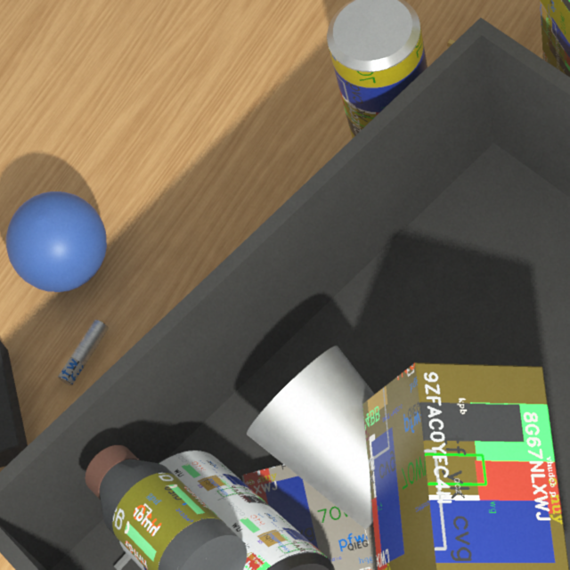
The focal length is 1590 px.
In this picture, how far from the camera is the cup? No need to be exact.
85 cm
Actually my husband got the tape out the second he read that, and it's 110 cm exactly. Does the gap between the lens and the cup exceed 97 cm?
Yes
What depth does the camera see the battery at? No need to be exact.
129 cm
